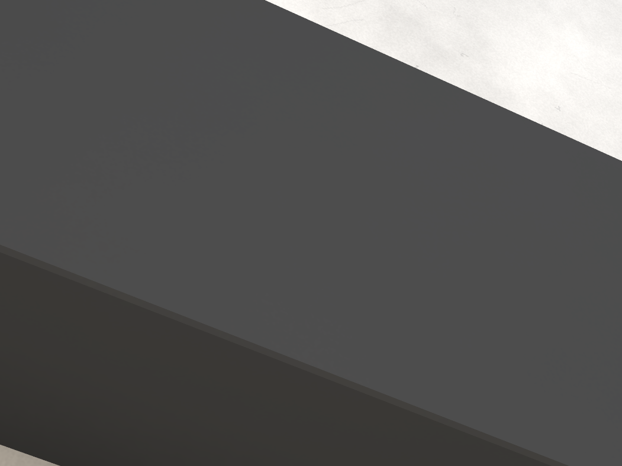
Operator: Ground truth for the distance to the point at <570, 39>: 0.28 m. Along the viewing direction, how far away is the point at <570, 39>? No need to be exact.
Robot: 0.28 m
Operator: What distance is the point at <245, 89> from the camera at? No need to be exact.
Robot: 0.15 m
